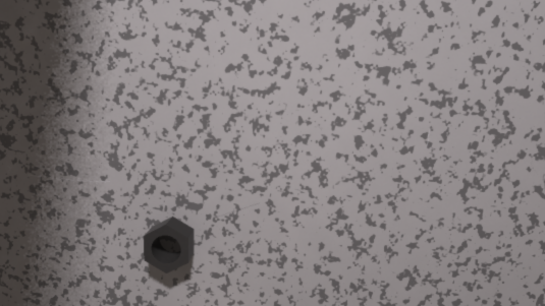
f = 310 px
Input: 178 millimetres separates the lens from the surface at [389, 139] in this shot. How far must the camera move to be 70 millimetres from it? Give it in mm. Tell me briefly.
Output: It works out to 108 millimetres.
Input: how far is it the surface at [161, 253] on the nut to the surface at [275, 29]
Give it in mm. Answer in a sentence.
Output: The direct distance between the surface at [161, 253] on the nut and the surface at [275, 29] works out to 142 millimetres.
